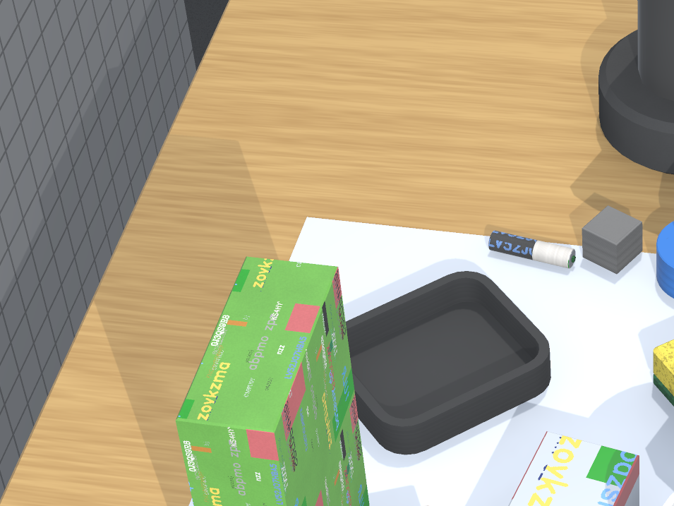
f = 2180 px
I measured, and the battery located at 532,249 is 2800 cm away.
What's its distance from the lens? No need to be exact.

That 2800 cm doesn't fit this picture. I'd estimate 111 cm.

